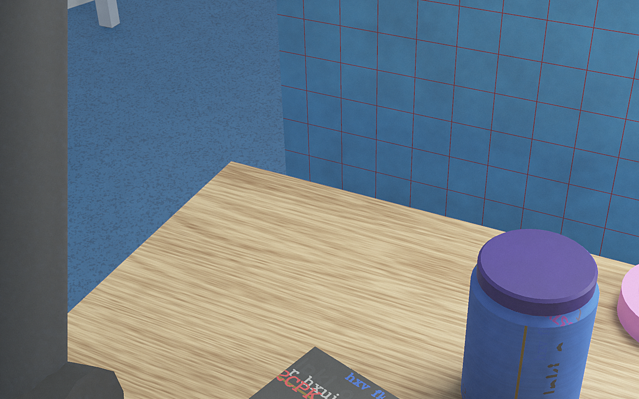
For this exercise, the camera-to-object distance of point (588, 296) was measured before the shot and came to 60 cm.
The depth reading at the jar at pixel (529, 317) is 59.7 cm.
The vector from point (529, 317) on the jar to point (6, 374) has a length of 33.3 cm.
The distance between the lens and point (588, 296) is 60 cm.
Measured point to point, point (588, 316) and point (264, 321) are 28.6 cm apart.
